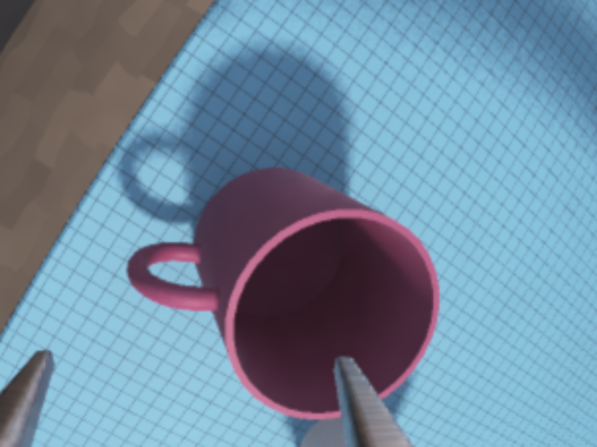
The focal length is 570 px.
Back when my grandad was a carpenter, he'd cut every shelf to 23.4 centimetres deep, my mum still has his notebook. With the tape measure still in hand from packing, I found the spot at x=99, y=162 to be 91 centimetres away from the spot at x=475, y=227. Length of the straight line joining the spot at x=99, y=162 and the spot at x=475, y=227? I get 91 centimetres.
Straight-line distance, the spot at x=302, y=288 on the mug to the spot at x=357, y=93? I get 11.6 centimetres.
